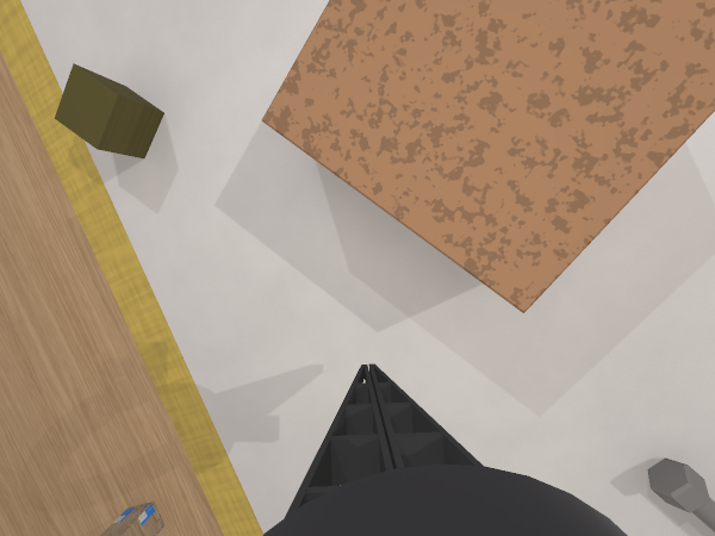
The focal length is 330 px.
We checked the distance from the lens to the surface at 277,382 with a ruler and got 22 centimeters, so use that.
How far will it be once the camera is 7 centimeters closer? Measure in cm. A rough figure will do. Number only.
15

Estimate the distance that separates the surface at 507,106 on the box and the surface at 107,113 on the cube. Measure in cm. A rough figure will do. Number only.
20

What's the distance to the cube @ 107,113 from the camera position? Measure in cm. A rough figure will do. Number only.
18

